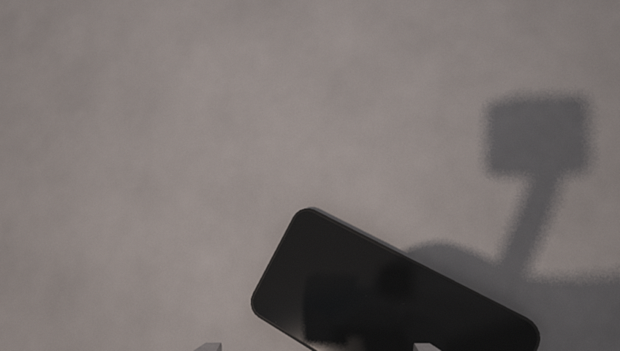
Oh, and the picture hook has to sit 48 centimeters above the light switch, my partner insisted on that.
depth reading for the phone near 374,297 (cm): 22.4
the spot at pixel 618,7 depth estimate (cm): 24.4
